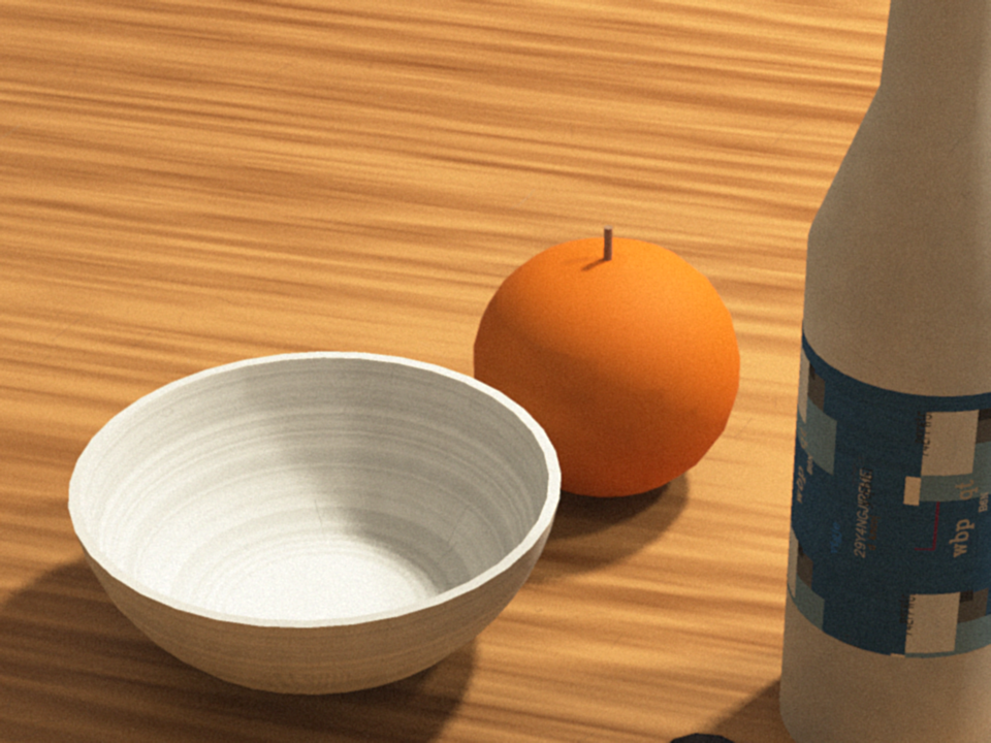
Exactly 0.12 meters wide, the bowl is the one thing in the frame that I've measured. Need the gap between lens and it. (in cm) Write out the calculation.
Physical span = 12.0 cm, as given
Edges: (73, 523), (551, 523)
Span in pixels = 551 - 73 = 478 px
Focal length ~ 2740 px
Depth = focal length * physical span / span in pixels = 2740 * 12.0 / 478 = 68.8 cm
